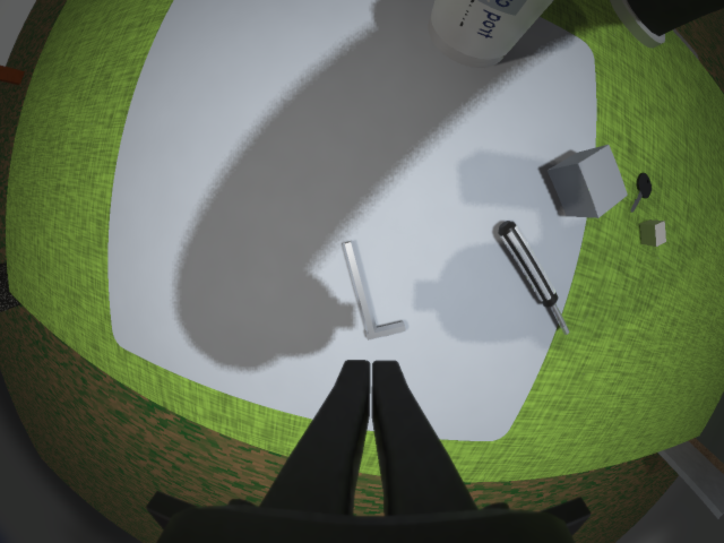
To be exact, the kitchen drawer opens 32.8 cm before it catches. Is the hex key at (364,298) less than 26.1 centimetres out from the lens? yes
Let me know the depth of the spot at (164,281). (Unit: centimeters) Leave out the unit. 21.3
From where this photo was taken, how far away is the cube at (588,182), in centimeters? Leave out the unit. 14.4
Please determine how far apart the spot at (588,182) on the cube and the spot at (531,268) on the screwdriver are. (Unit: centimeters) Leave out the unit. 7.6
